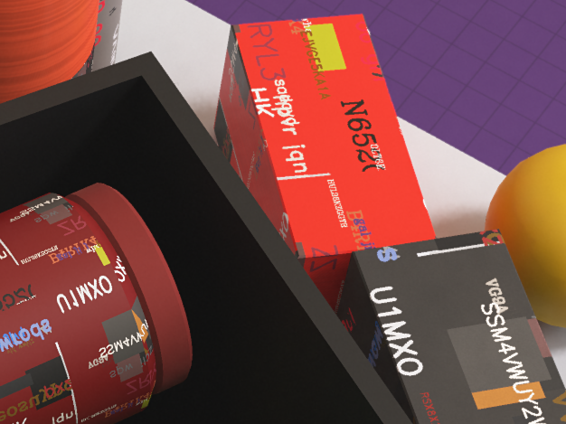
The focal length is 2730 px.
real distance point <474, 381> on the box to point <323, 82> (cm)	17.1
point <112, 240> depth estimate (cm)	95.7
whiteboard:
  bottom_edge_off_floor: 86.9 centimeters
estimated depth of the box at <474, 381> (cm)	112
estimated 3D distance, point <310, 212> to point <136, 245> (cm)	22.2
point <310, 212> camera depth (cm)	117
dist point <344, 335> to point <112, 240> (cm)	8.8
